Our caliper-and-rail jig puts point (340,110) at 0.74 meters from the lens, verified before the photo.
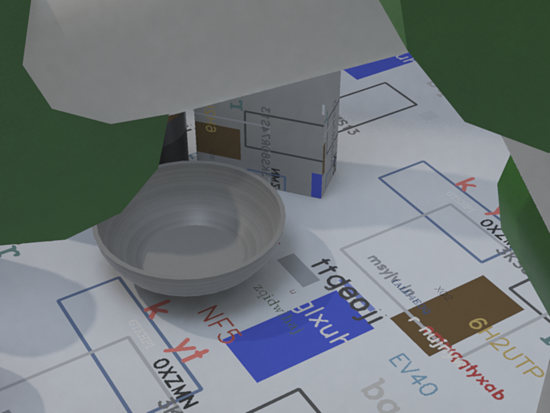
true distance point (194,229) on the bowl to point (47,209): 0.318 meters
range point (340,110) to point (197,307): 0.241 meters
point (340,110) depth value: 0.74 meters
